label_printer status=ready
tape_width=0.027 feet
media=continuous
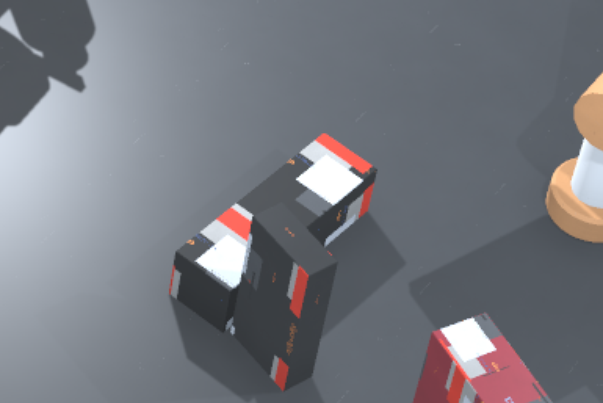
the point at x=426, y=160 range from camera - 9.5 feet
